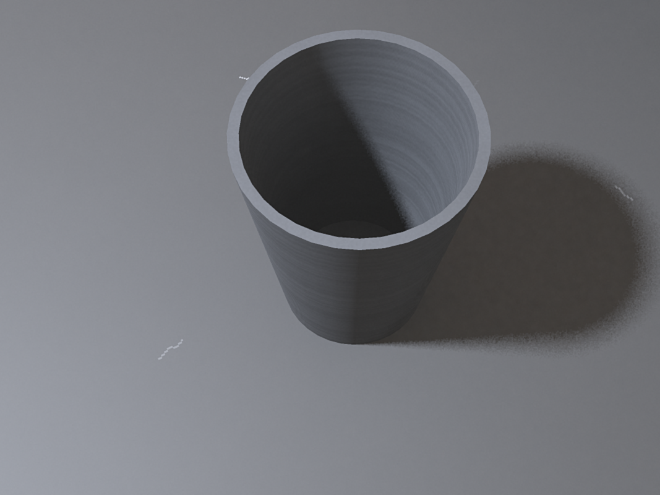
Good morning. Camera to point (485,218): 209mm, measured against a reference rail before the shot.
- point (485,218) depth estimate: 209mm
